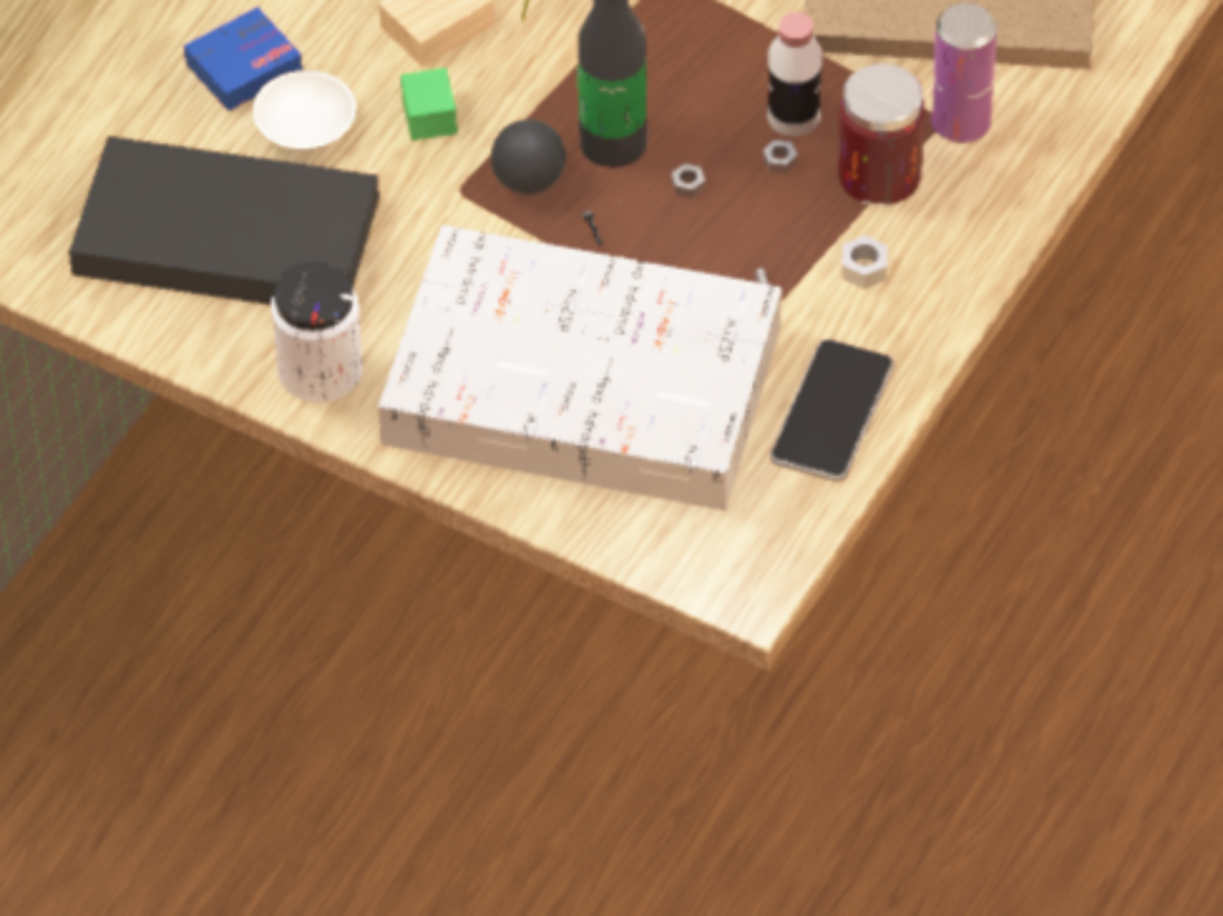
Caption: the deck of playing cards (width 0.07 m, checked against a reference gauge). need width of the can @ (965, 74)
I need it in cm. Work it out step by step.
Depth ≈ 504.2 cm
Edge pixels: (933, 71), (993, 74)
Size in pixels = √((993 - 933)² + (74 - 71)²) = 60 px
Focal length ≈ 5800 px
Actual size = depth · size in pixels / focal length = 504.2 · 60 / 5800 = 5.2 cm
